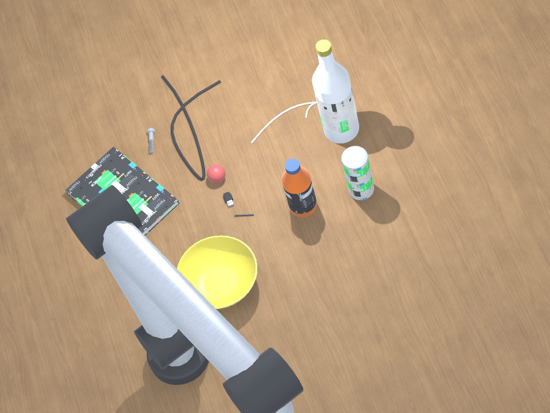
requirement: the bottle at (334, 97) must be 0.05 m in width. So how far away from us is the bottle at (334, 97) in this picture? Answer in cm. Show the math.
Actual span ≈ 7.4 cm
Endpoints: (315, 95), (351, 87)
Span in pixels = √((351 − 315)² + (95 − 87)²) = 37 px
Focal length ≈ 1680 px
Depth = focal length × actual span ÷ span in pixels = 1680 × 7.4 ÷ 37 = 336.0 cm
